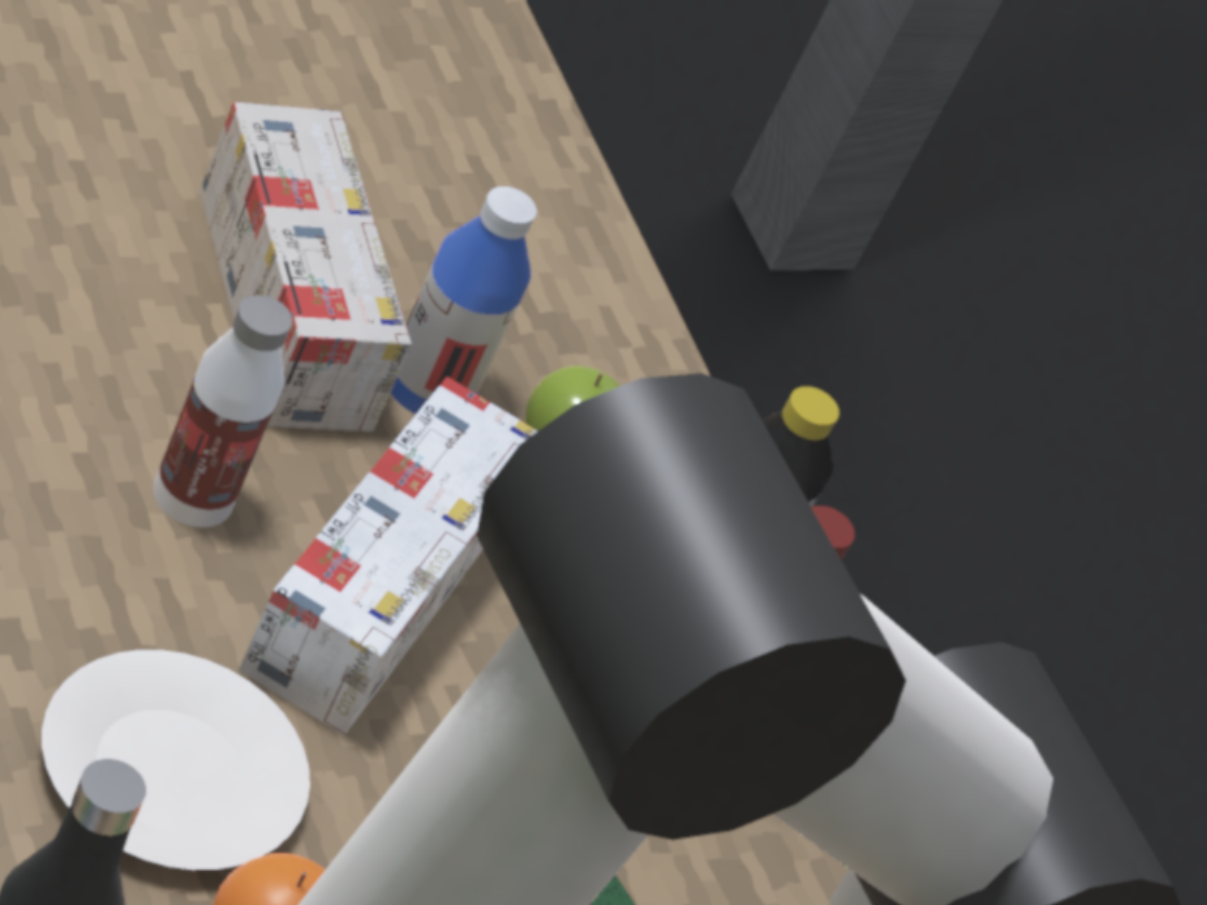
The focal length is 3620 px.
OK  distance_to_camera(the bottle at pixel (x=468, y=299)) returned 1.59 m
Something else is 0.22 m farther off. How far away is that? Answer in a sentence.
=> It works out to 1.81 m.
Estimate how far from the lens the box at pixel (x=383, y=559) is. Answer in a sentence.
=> The distance from the camera to the box at pixel (x=383, y=559) is 1.5 m.
